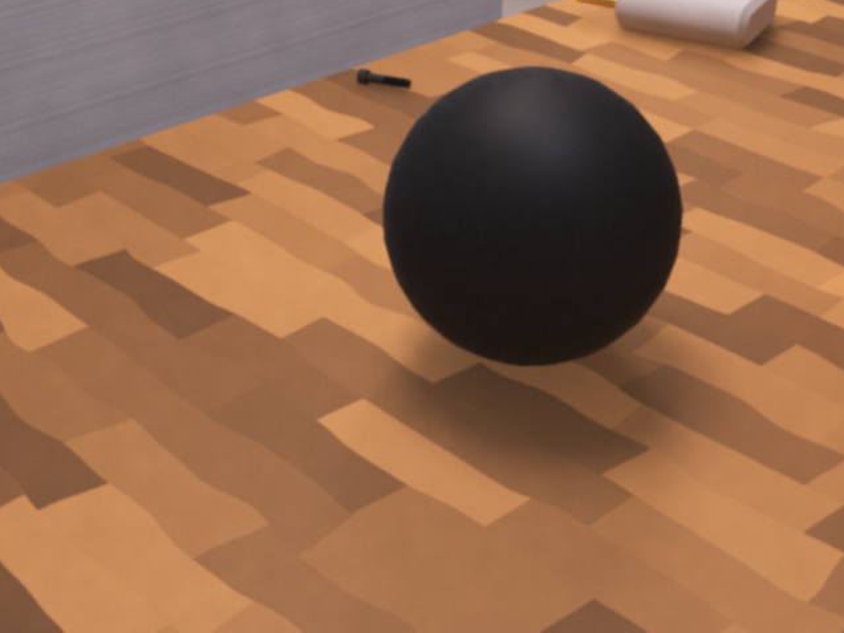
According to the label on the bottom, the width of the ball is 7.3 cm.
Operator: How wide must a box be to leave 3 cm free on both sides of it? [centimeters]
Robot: 13.3 cm
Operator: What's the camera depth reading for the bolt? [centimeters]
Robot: about 53.8 cm
